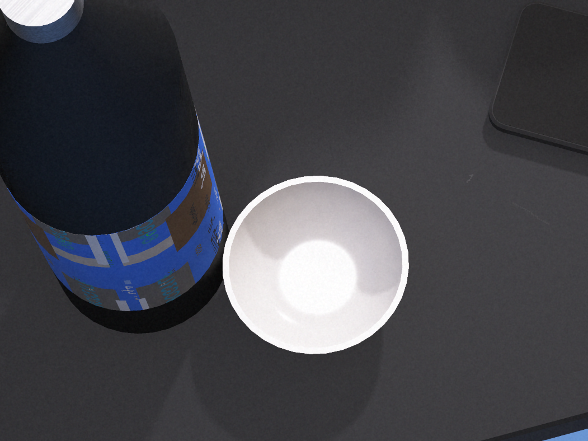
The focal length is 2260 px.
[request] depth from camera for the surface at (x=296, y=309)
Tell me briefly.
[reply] Along the camera's viewing axis, the surface at (x=296, y=309) is 1101 mm out.
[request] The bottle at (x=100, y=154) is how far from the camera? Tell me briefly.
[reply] The bottle at (x=100, y=154) sits 882 mm from the camera.
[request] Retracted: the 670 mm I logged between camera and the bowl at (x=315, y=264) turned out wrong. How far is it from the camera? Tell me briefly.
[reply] The camera is separated from the bowl at (x=315, y=264) by 1108 mm.
